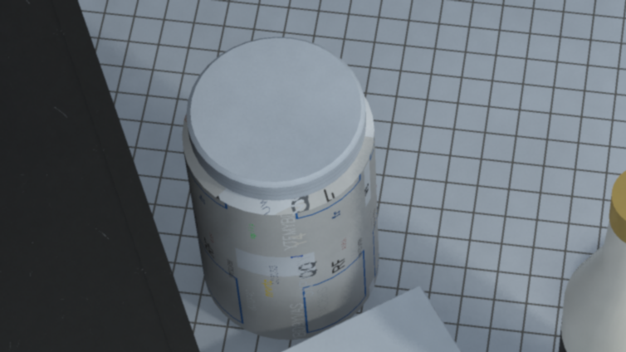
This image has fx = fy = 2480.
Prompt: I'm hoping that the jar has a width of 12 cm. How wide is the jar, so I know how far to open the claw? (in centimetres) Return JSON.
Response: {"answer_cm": 9}

